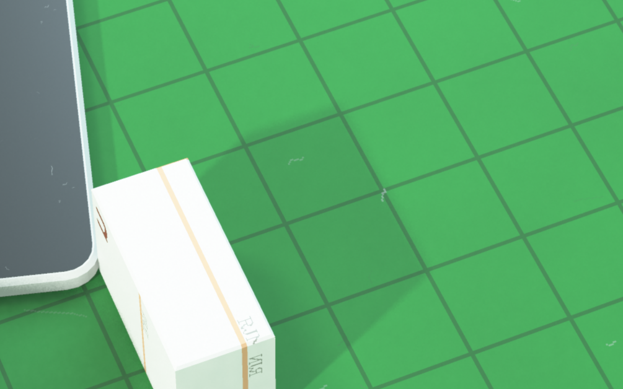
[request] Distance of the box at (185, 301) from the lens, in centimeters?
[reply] about 79.3 centimeters
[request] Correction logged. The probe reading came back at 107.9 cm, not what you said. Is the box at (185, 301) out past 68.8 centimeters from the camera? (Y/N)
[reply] Y
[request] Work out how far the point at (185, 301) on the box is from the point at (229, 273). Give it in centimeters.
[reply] about 2.1 centimeters
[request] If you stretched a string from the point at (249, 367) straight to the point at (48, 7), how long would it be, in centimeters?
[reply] about 22.2 centimeters
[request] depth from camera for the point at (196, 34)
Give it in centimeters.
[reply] about 122.9 centimeters
